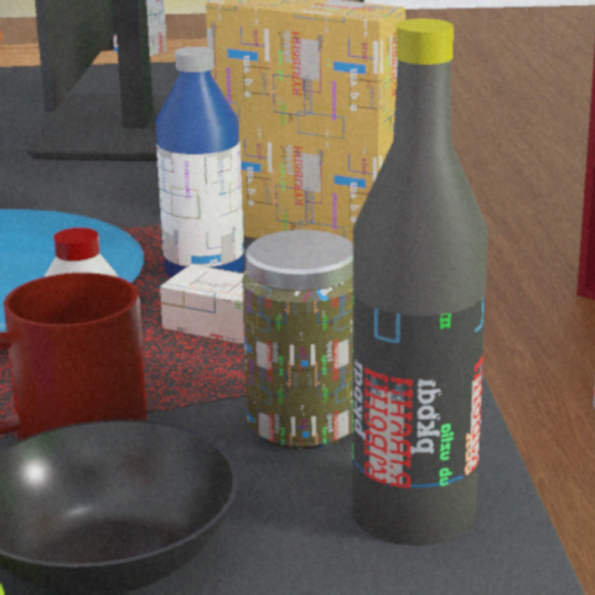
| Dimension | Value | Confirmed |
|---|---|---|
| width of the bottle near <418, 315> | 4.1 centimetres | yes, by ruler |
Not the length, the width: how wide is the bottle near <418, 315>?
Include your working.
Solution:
Actual size ≈ 4.1 cm (your figure)
So the width is 4.1 cm.
